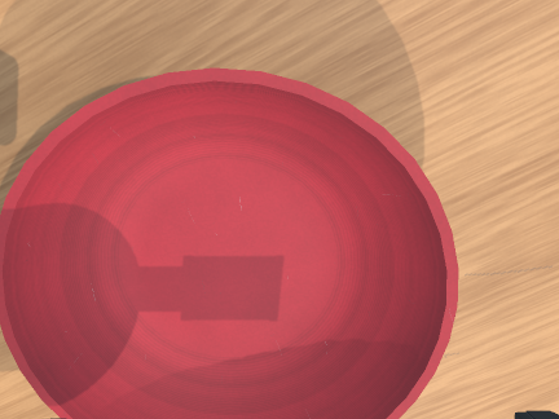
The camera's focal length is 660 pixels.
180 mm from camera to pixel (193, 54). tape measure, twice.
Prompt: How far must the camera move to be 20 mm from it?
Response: 160 mm

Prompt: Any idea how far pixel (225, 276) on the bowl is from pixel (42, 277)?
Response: 54 mm

